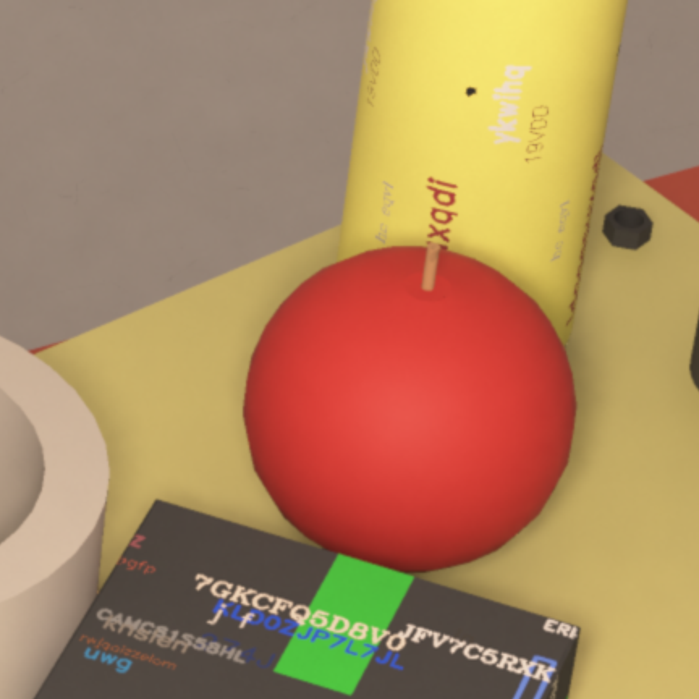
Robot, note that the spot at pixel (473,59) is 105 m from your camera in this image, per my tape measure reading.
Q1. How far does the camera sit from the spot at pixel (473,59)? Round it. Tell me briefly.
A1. It looks closer to 105 centimeters, so I'd double-check that 105 m.

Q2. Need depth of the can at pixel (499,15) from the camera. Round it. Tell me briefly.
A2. Close to 105 centimeters.

